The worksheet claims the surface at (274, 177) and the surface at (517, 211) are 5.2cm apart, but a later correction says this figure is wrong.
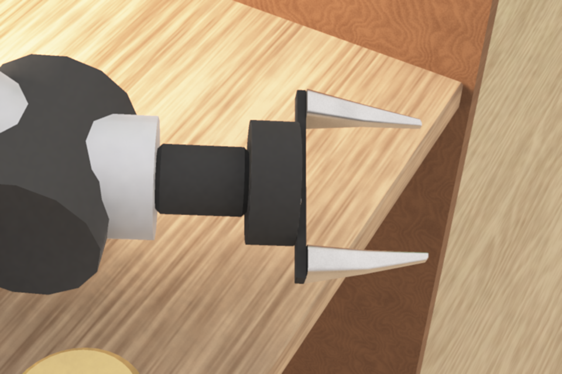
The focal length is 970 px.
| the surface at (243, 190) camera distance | 57.5cm |
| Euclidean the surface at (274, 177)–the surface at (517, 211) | 112.7cm |
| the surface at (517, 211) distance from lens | 161.3cm |
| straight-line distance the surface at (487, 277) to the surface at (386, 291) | 49.5cm |
